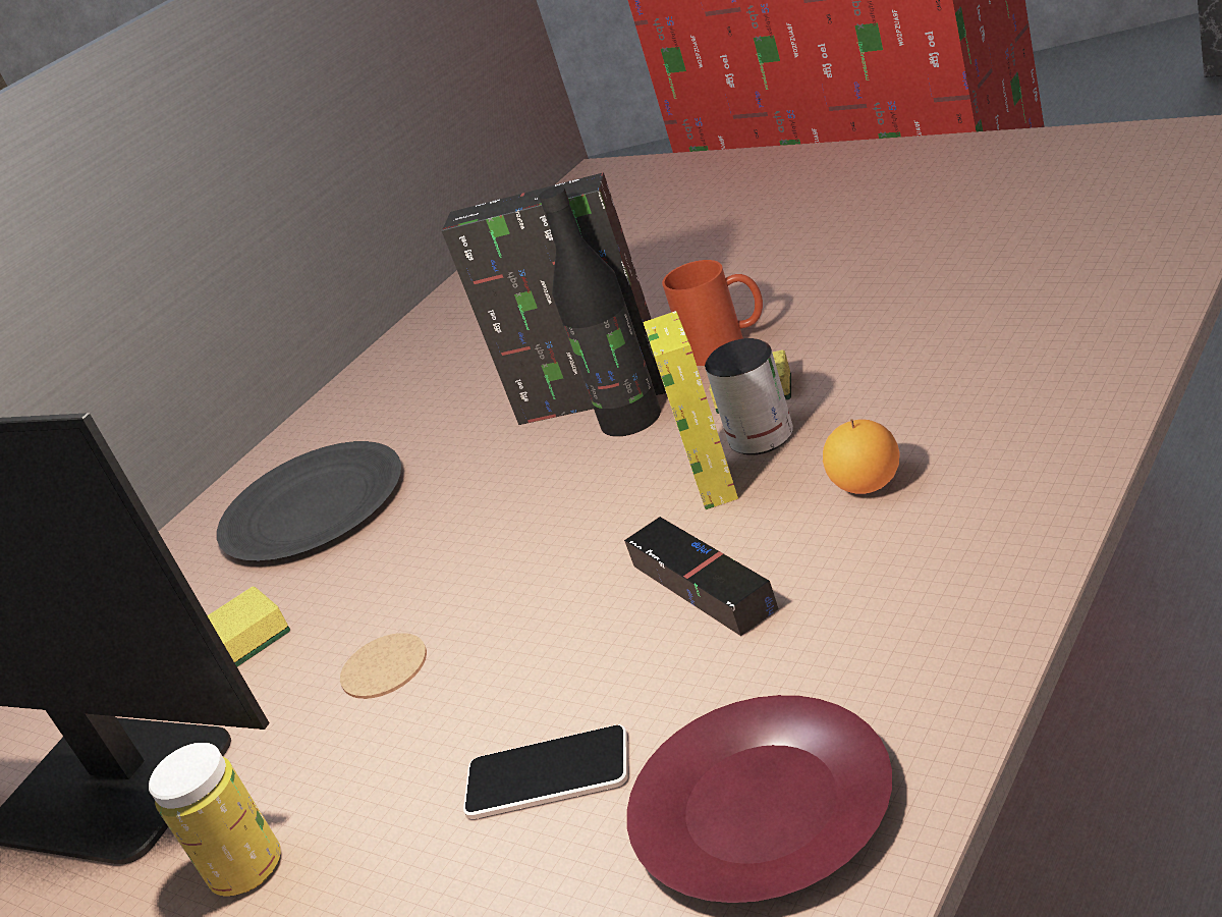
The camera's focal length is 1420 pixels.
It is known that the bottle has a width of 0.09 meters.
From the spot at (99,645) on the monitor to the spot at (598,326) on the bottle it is 0.78 meters.
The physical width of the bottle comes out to 0.09 meters.
